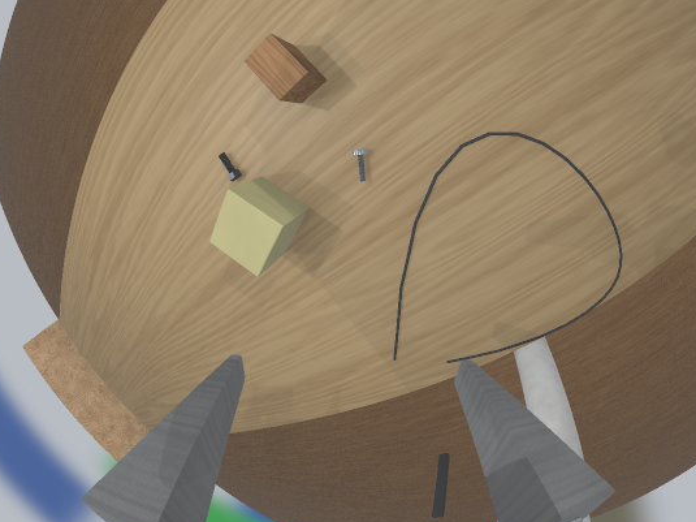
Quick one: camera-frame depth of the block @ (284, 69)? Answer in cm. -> 18.3 centimetres.
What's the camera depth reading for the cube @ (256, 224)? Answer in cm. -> 22.8 centimetres.
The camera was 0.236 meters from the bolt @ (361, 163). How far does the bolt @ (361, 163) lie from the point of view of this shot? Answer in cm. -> 23.6 centimetres.
